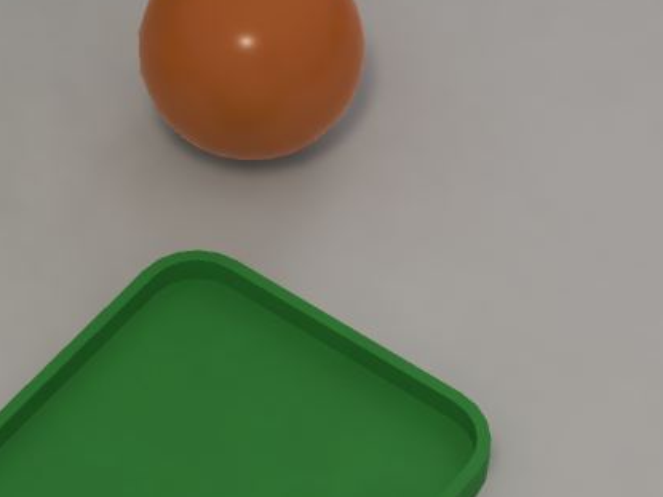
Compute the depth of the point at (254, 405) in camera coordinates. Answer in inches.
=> About 33.2 inches from the camera.
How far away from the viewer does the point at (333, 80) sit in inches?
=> Estimated at 34.3 inches.
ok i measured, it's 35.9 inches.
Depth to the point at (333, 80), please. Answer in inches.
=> The depth is 35.9 inches.
